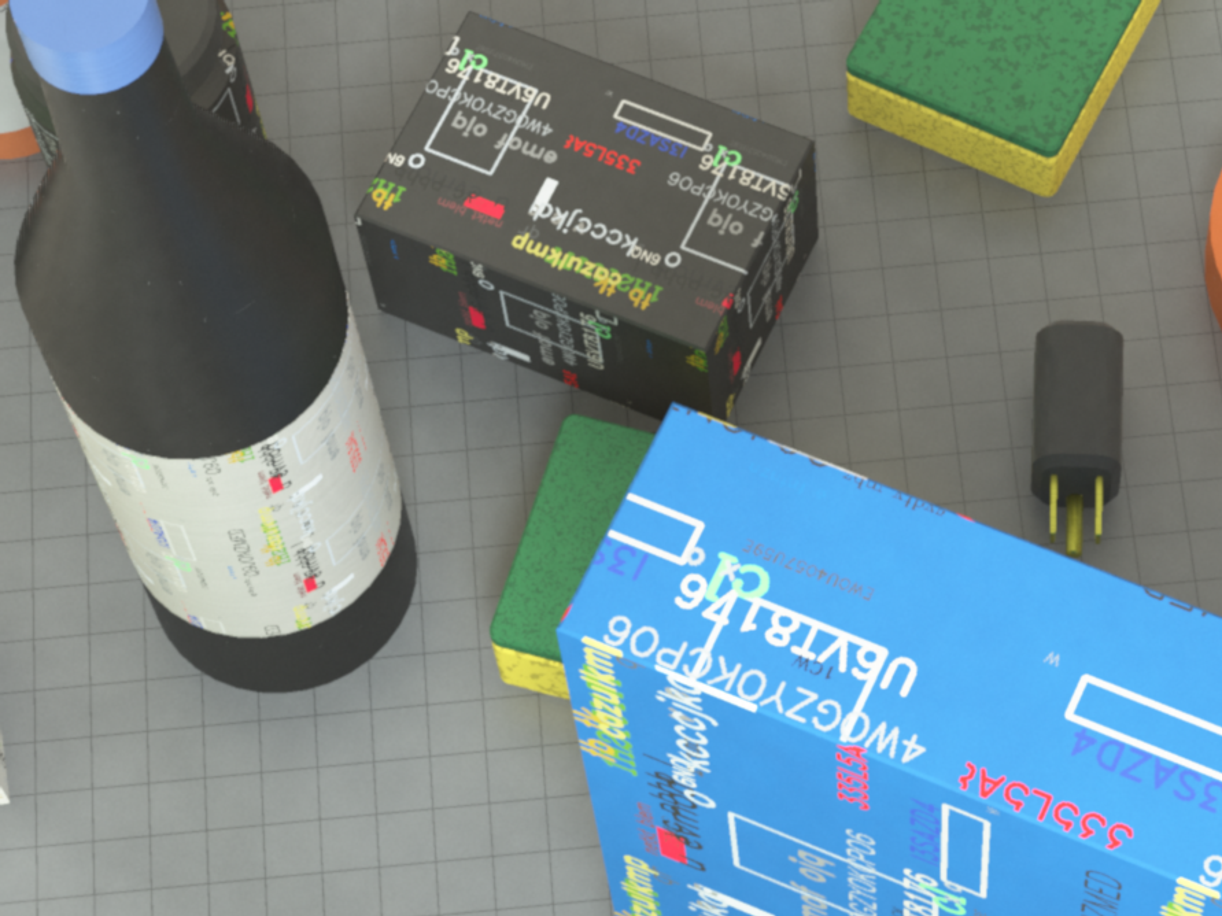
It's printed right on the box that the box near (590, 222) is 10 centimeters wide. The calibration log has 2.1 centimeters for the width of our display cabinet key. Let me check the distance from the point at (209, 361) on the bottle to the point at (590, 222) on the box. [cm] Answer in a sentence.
A straight line from the point at (209, 361) on the bottle to the point at (590, 222) on the box would be 15.8 centimeters long.

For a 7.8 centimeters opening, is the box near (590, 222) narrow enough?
nope

